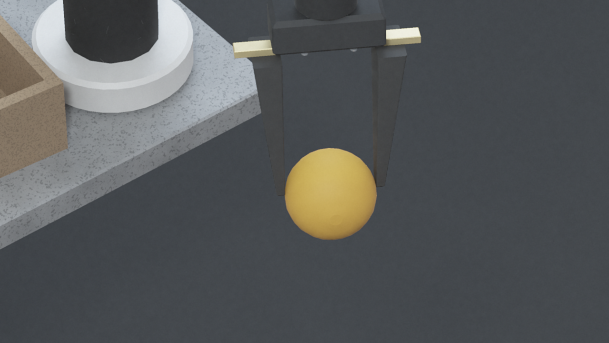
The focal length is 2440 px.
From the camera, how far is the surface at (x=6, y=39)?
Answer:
Looks like 2.08 m.
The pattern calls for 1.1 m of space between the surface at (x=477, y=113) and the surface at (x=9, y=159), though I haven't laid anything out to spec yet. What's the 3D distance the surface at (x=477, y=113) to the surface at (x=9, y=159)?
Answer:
About 1.15 m, straight-line.
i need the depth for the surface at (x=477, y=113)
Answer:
3.11 m or so.
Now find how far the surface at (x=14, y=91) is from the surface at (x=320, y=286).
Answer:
That's roughly 0.83 m.
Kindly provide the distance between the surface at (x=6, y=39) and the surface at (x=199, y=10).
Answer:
Around 1.17 m, point to point.
